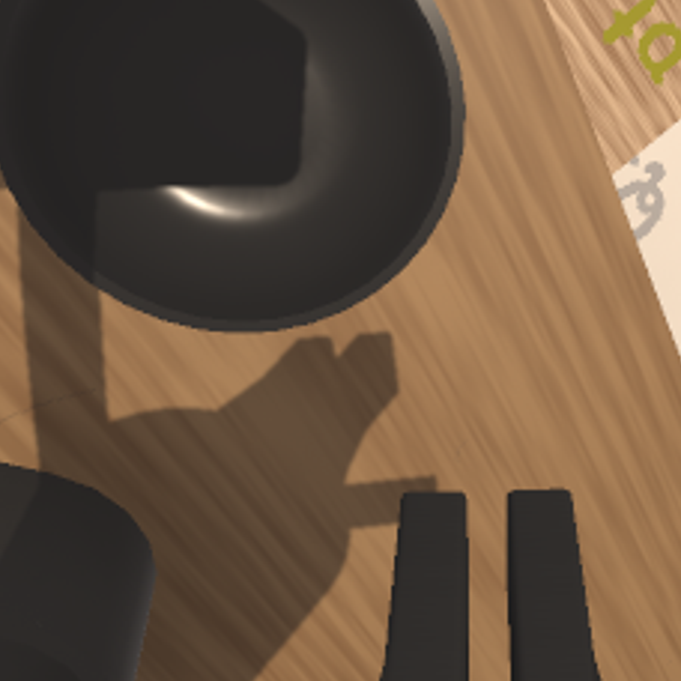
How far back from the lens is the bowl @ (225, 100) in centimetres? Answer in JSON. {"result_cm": 18.2}
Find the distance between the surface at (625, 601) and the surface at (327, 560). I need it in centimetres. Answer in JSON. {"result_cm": 10.6}
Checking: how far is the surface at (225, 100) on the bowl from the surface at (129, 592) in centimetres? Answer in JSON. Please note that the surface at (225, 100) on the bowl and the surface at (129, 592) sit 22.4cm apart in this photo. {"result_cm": 22.4}
